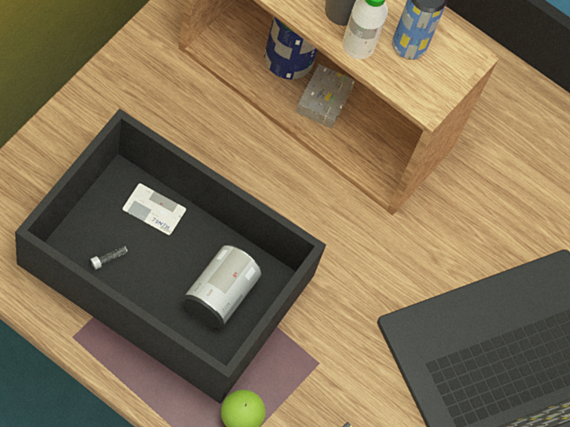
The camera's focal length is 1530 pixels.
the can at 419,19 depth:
2.15m
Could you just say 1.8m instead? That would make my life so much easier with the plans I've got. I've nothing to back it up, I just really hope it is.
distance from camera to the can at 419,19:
2.15m
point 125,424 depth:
3.05m
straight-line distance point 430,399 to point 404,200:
0.33m
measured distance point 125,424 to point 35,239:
0.91m
